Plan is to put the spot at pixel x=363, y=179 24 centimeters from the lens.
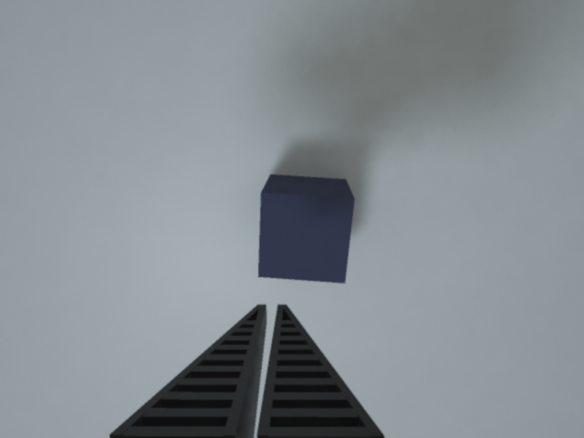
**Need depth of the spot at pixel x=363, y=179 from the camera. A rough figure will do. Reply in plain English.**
The spot at pixel x=363, y=179 sits 21 centimeters from the camera.

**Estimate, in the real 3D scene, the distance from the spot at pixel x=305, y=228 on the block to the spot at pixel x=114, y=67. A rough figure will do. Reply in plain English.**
The distance from the spot at pixel x=305, y=228 on the block to the spot at pixel x=114, y=67 is 13 centimeters.

